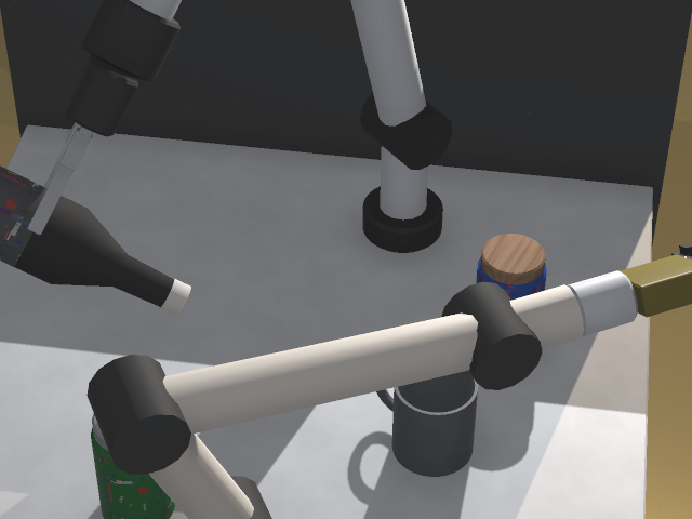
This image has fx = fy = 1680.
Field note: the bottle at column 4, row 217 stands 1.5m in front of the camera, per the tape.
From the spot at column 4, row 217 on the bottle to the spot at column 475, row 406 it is 0.5m.
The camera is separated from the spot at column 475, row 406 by 1.6m.
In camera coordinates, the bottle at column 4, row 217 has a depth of 1.5m.
